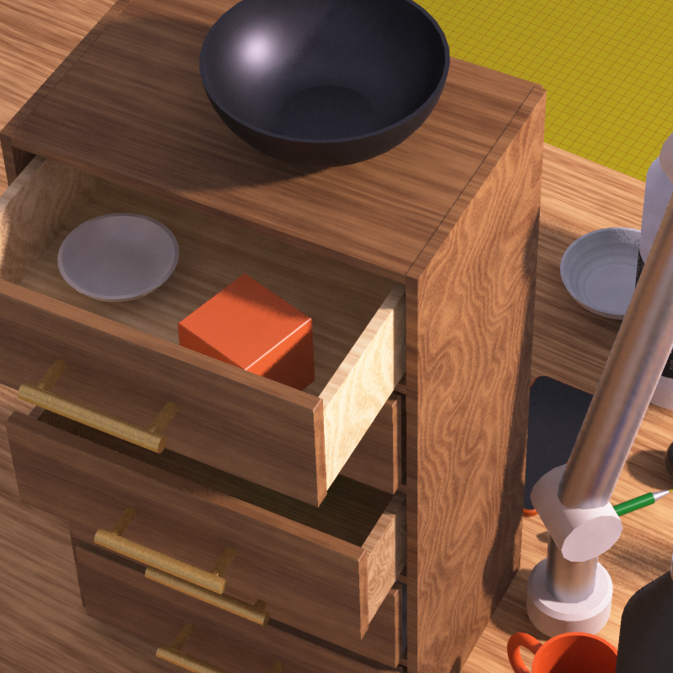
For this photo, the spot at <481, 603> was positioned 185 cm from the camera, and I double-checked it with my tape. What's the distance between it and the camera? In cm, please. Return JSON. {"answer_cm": 185}
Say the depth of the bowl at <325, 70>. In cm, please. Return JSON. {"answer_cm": 156}
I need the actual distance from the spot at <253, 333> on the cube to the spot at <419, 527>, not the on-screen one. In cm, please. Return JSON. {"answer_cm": 23}
